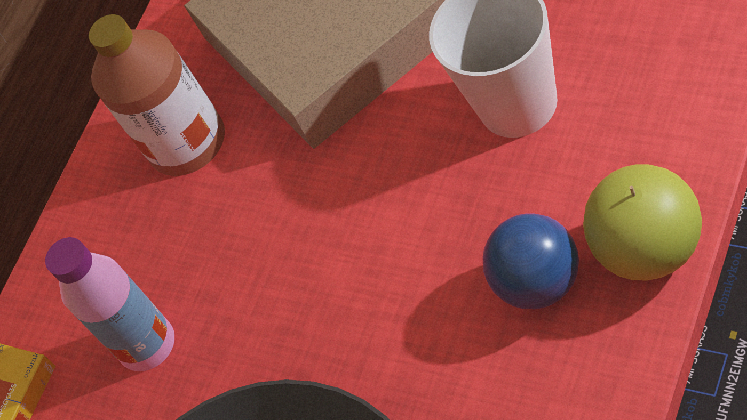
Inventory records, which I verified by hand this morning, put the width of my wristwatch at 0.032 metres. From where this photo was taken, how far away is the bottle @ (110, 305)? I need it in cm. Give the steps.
Actual size ≈ 4.7 cm
Opposite edges: (84, 325), (132, 279)
Size in pixels = √((132 - 84)² + (325 - 279)²) = 66 px
Focal length ≈ 1620 px
Distance = focal length · actual size / size in pixels = 1620 · 4.7 / 66 = 115.4 cm
